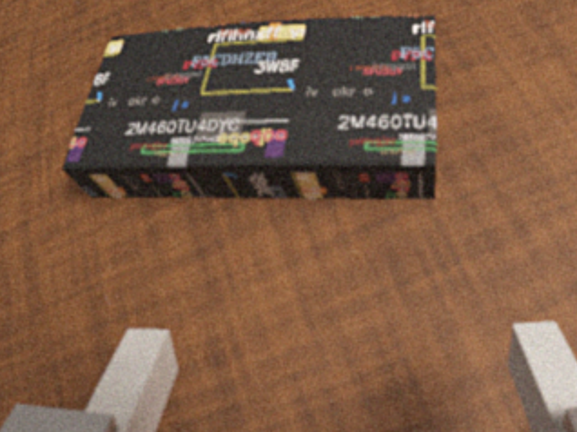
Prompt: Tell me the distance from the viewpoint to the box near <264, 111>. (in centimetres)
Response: 17.2

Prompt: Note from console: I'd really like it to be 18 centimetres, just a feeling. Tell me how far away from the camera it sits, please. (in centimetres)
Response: 17.2

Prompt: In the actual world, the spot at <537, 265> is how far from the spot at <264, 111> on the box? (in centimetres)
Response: 9.4

